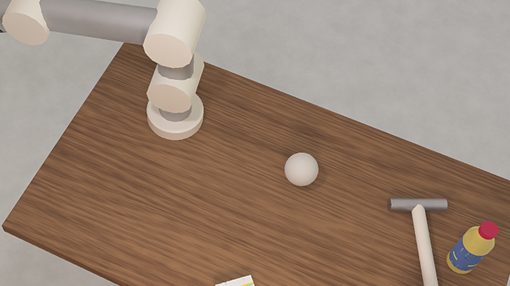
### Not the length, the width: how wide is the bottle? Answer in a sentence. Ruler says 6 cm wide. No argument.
The bottle measures 6 cm across.

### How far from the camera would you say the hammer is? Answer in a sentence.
The camera sees the hammer at a depth of 161 cm.

